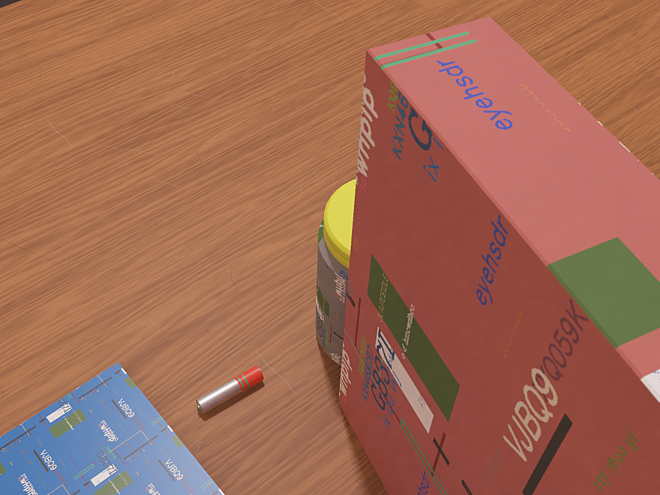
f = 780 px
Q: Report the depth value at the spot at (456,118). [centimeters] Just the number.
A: 26.8
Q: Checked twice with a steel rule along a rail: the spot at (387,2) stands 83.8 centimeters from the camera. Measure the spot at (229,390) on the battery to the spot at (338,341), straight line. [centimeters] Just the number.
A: 7.9
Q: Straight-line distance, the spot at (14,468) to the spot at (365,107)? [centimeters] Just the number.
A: 32.4
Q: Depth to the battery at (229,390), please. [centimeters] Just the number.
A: 52
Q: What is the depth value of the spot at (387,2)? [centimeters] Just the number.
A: 83.8
